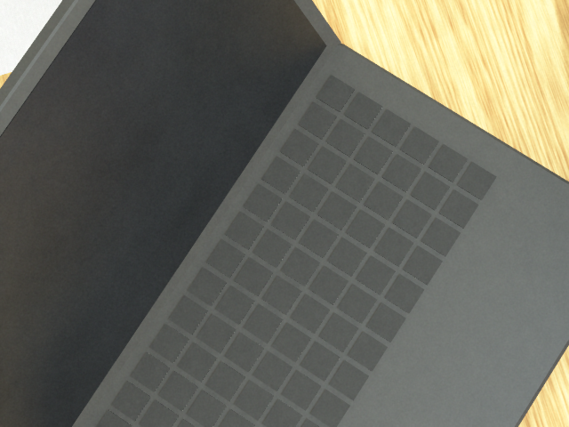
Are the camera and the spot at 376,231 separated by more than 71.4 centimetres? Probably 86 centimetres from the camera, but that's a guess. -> No
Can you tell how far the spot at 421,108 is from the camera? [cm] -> That's 62.8 centimetres.
